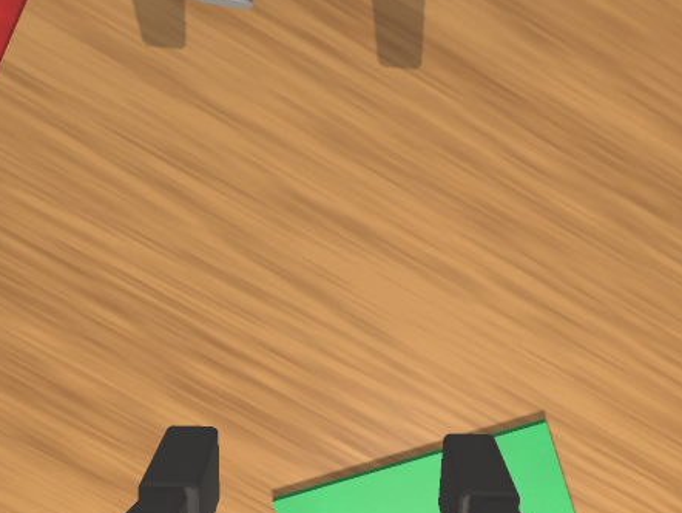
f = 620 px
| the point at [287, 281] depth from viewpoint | 17.4 cm |
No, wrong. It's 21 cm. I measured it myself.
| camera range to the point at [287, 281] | 21 cm |
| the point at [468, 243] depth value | 20.5 cm |
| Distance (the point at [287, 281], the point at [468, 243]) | 6.2 cm |
